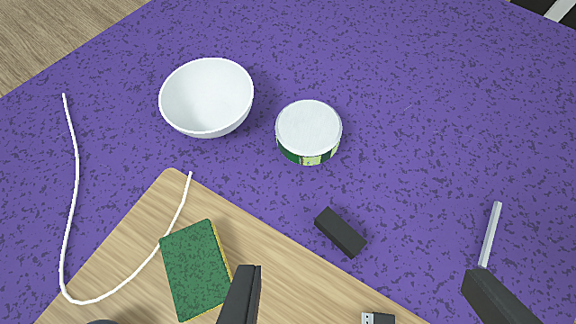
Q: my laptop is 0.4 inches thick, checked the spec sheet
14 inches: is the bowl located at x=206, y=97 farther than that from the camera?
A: yes
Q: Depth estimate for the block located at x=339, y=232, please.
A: about 12.5 inches
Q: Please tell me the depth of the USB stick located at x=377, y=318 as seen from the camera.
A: about 11.5 inches
